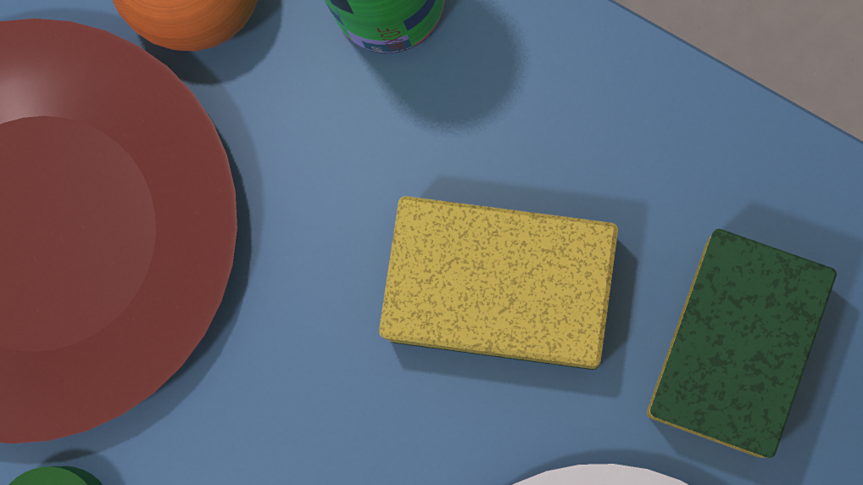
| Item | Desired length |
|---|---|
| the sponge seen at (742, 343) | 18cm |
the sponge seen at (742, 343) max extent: 8.6cm
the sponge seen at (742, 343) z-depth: 53.5cm
